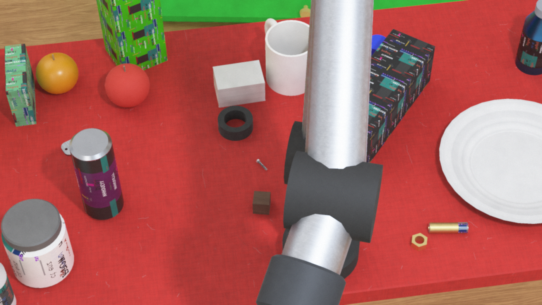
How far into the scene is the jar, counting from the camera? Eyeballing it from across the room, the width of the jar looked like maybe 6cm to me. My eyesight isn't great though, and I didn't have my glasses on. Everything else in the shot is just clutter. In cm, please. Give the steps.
Real size ~ 7.6 cm
Endpoints: (6, 252), (67, 234)
Size in the image = sqrt((67 - 6)**2 + (252 - 234)**2) = 64 px
Focal length ~ 1050 px
Depth = focal length * real size / size in the image = 1050 * 7.6 / 64 = 124.7 cm
